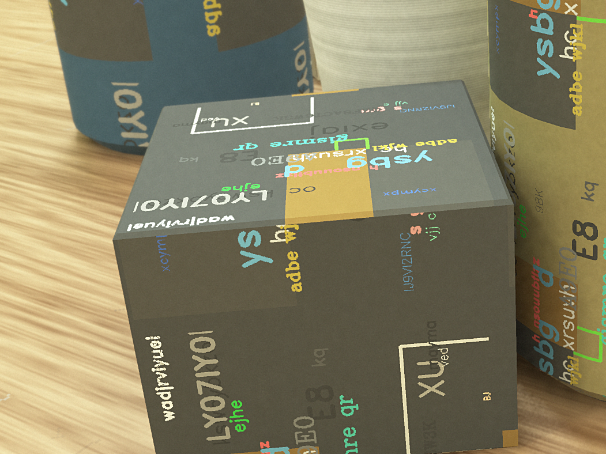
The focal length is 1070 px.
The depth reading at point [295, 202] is 18.7 cm.
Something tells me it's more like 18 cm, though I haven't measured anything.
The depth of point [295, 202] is 18.7 cm.
